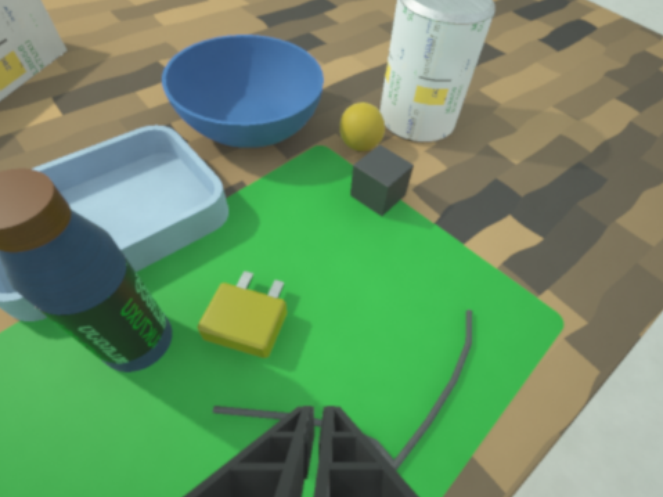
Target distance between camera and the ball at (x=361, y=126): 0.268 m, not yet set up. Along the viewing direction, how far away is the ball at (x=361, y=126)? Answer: 0.335 m
